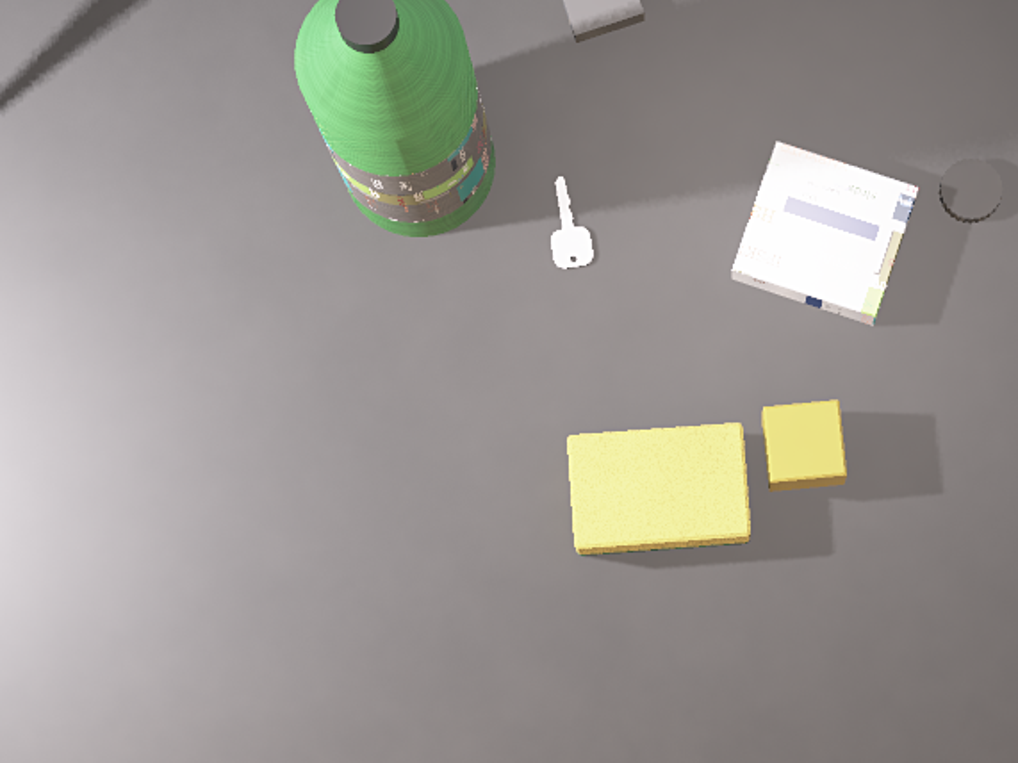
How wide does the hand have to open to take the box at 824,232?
0.09 metres
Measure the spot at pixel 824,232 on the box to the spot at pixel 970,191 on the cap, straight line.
0.09 metres
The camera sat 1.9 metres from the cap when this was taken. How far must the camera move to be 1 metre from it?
0.9 metres
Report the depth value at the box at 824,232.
1.88 metres
